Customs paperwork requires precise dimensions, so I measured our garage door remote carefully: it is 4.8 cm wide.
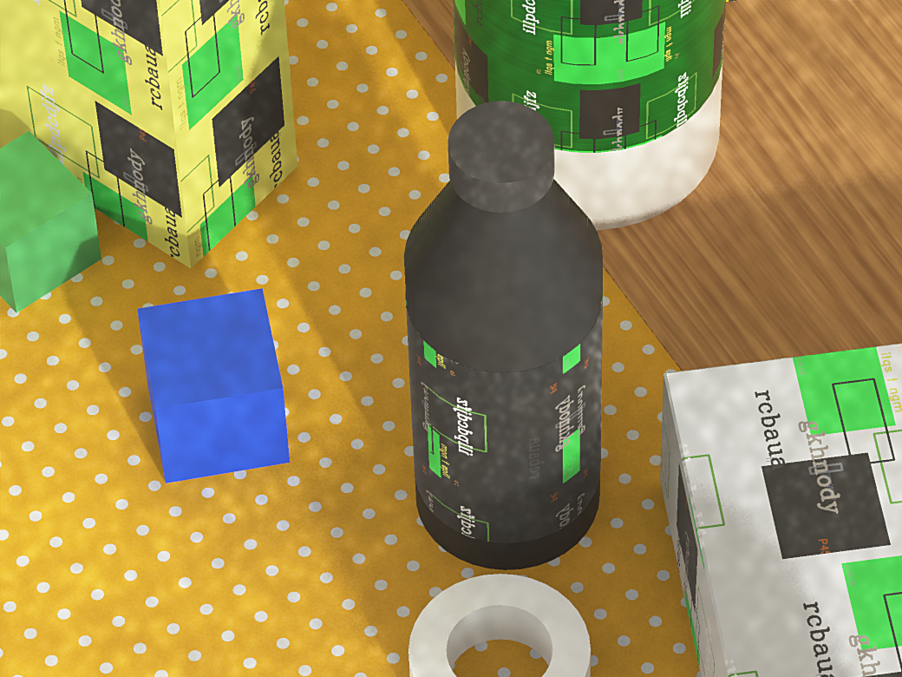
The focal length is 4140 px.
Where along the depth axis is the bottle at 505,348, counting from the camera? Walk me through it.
Physical span ≈ 5.7 cm
Edge pixels: (408, 335), (602, 335)
Span in pixels = 602 − 408 = 194 px
Distance = focal length × physical span ÷ span in pixels = 4140 × 5.7 ÷ 194 = 121.6 cm
